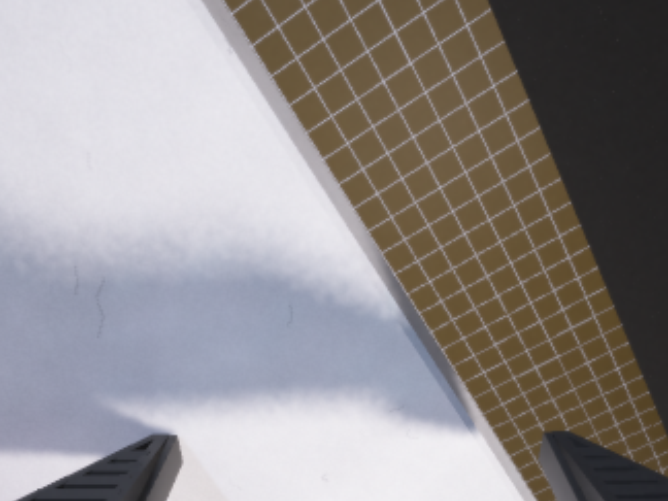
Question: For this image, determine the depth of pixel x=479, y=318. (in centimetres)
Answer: 101.8 centimetres

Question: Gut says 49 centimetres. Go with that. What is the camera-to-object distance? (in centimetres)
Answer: 101.8 centimetres

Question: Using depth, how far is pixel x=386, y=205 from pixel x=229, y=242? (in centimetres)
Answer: 83.2 centimetres

